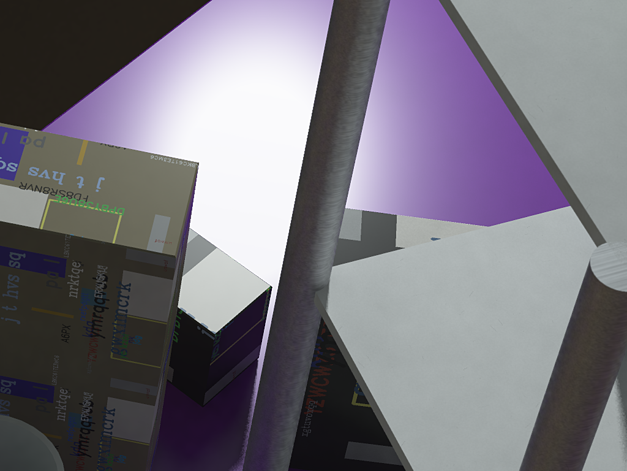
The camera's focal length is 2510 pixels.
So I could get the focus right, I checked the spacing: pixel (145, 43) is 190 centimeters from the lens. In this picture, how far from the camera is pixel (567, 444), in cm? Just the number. 73.9
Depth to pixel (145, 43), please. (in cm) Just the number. 190
